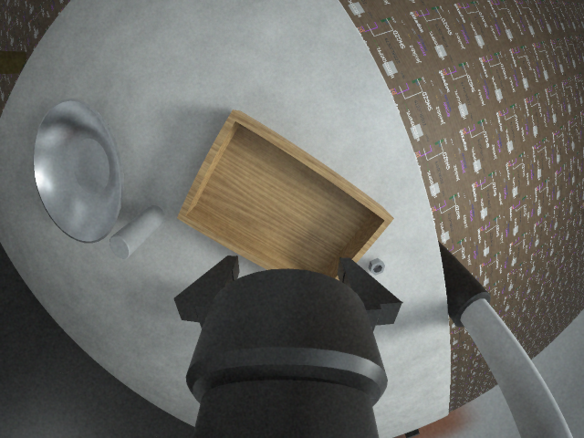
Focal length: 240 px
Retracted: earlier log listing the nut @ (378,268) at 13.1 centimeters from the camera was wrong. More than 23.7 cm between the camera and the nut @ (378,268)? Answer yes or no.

yes

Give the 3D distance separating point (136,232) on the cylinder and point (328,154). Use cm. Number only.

22.2

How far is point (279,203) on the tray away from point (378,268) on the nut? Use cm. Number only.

16.2

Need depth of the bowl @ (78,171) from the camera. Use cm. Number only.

24.6

